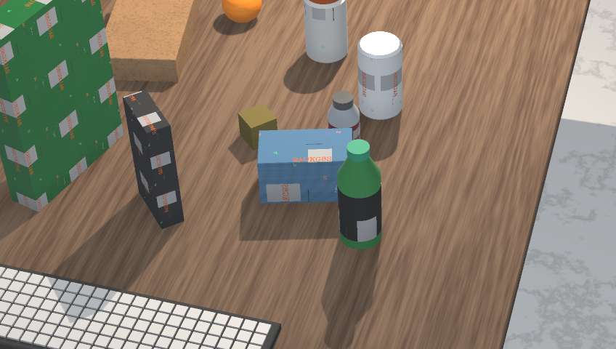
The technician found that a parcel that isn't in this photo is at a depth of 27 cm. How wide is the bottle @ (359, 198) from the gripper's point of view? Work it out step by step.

Distance from the camera: about 181.1 cm
Endpoints: (338, 194), (381, 193)
Size in the image = sqrt((381 - 338)^2 + (194 - 193)^2) = 43 px
Focal length: about 1370 px
True size = distance from the camera * size in the image / focal length = 181.1 * 43 / 1370 = 5.7 cm
